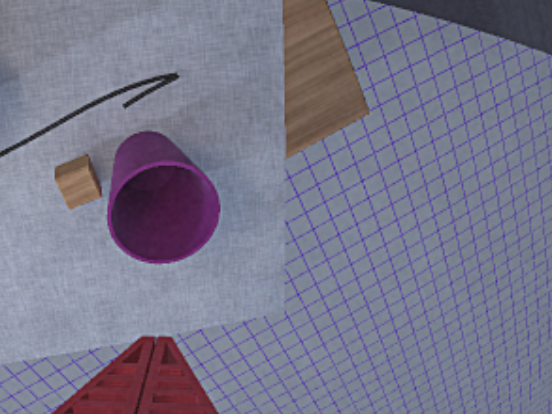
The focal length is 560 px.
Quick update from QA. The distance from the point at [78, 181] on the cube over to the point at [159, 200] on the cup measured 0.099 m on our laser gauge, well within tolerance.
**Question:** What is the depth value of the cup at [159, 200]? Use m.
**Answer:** ~0.642 m

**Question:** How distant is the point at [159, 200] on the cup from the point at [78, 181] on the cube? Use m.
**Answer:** 0.099 m

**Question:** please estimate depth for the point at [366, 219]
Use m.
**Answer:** ~2.092 m

